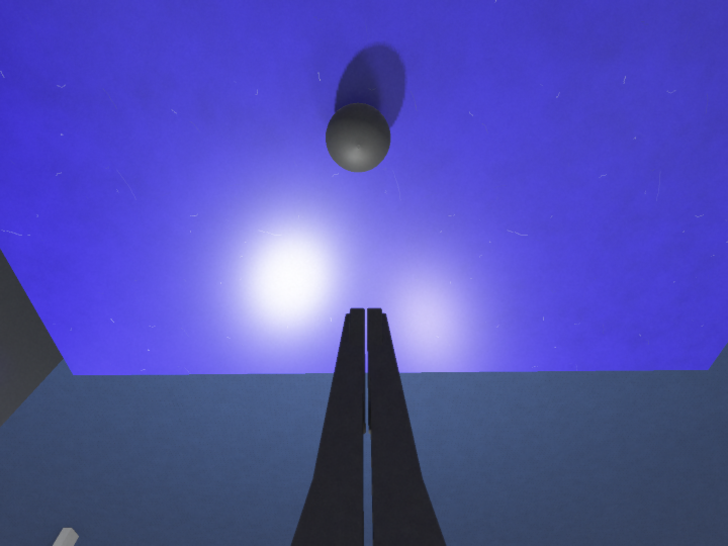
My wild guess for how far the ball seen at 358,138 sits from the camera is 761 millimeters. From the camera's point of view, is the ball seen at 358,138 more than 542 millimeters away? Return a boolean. false
